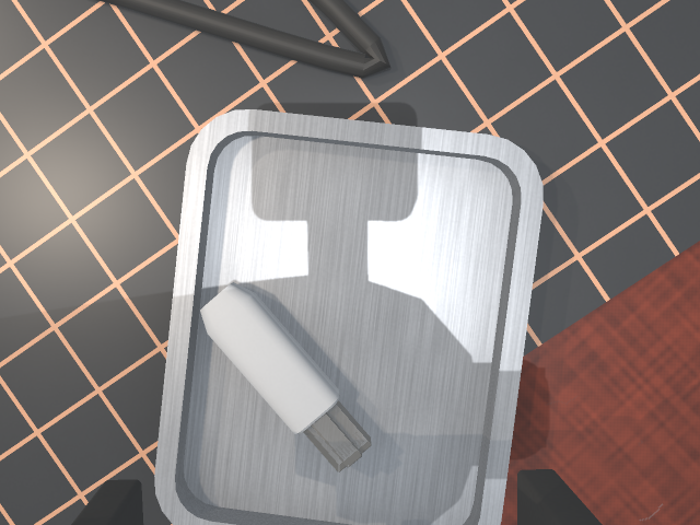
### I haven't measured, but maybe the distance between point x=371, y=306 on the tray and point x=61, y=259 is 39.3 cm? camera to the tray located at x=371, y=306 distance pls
approximately 19.5 cm

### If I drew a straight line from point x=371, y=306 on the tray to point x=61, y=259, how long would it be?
approximately 8.9 cm

